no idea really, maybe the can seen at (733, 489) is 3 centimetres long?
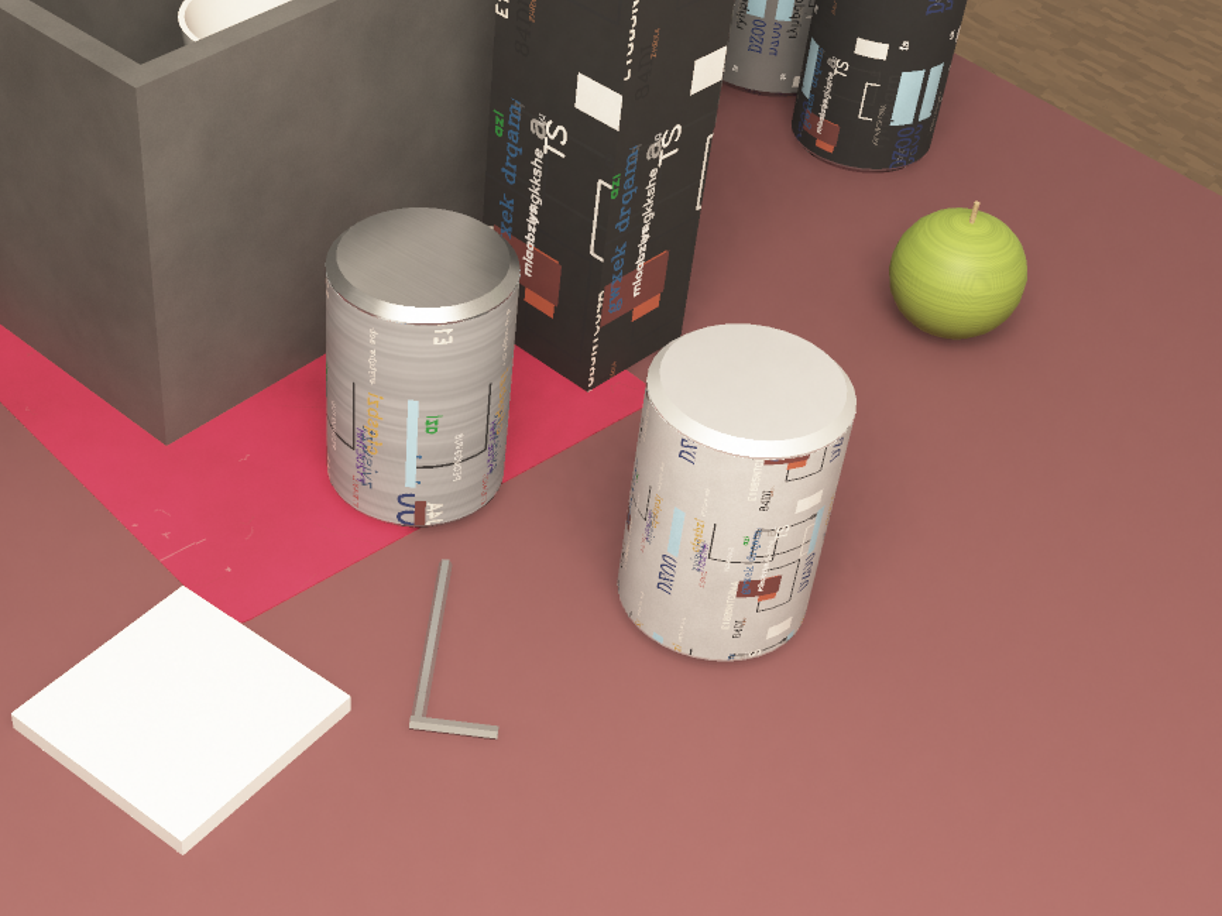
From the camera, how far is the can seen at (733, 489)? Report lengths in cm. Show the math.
True size ≈ 12.5 cm
Endpoints: (686, 654), (767, 328)
Size in pixels = √((767 − 686)² + (654 − 328)²) = 336 px
Focal length ≈ 1820 px
Depth = focal length × true size / size in pixels = 1820 × 12.5 / 336 = 67.7 cm
